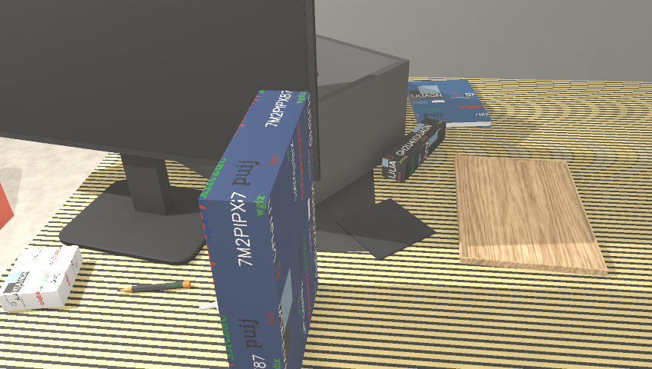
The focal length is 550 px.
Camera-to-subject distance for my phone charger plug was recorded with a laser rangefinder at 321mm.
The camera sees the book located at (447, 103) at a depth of 1134mm.
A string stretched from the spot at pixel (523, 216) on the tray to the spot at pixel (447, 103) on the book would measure 382mm.
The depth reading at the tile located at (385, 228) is 806mm.
